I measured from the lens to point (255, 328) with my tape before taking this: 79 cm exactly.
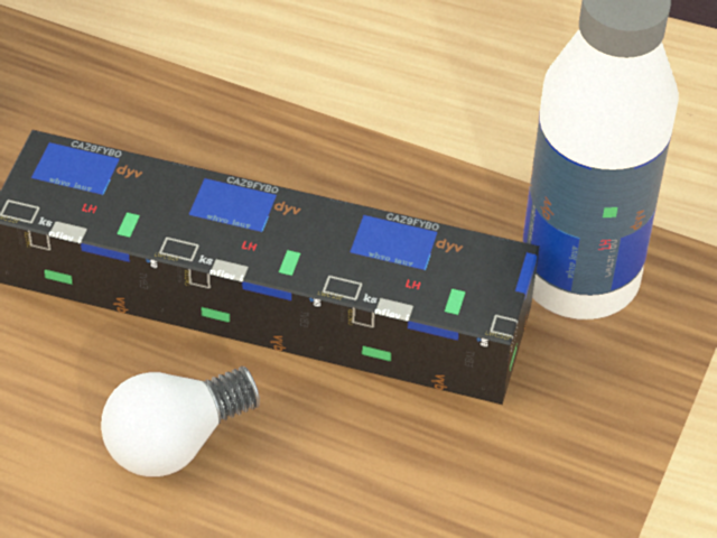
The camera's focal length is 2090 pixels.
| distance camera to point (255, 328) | 79 cm |
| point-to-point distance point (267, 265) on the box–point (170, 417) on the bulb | 7 cm |
